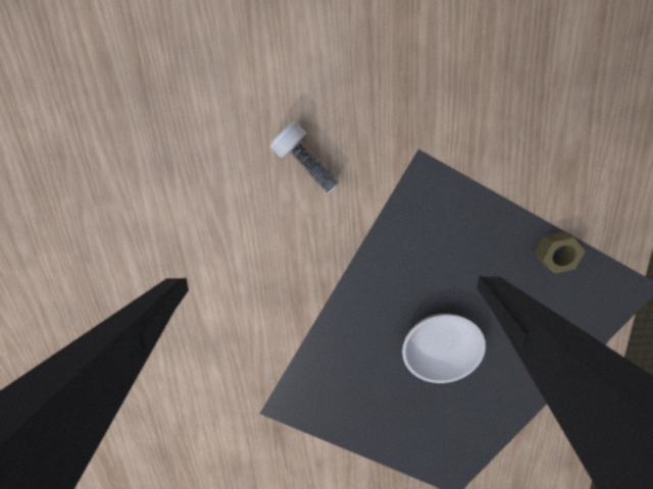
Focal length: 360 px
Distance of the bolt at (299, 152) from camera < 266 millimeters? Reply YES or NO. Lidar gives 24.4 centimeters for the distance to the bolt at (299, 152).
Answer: YES.
